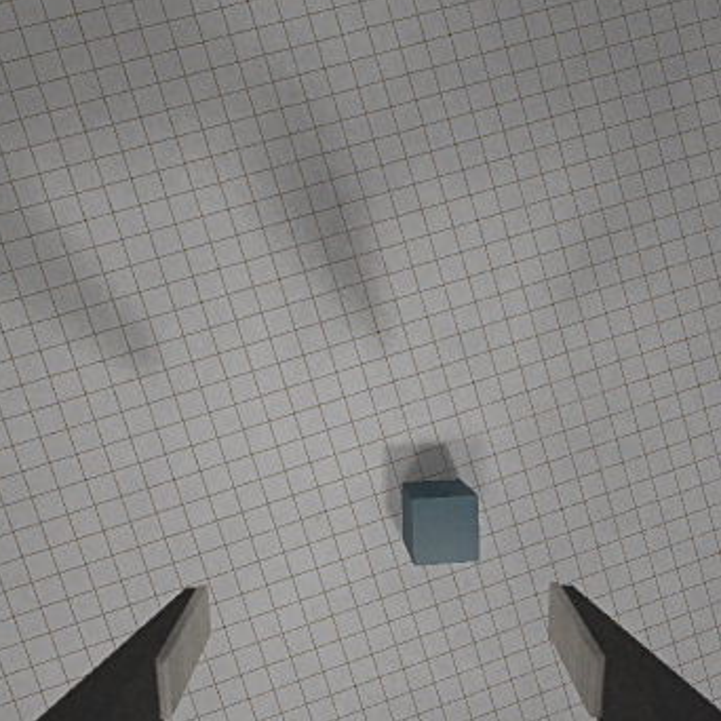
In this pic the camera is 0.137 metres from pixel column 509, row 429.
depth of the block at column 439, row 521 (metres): 0.12
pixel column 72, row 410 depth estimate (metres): 0.128
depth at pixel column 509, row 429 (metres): 0.137
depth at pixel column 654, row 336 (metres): 0.14
